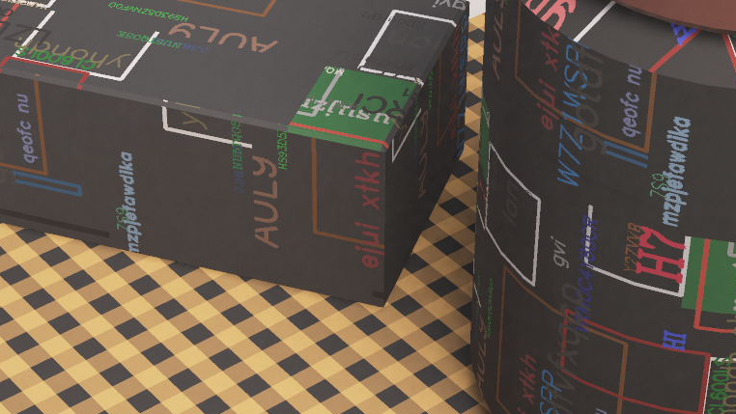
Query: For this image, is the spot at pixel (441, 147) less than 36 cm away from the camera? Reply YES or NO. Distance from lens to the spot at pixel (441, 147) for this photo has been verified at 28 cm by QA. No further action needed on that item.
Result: YES
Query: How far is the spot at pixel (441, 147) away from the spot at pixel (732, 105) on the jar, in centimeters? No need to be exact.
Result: I get 8 cm.
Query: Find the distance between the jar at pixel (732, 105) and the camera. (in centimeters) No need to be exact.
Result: The depth is 20 cm.
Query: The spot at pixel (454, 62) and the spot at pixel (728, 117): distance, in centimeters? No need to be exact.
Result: 8 cm
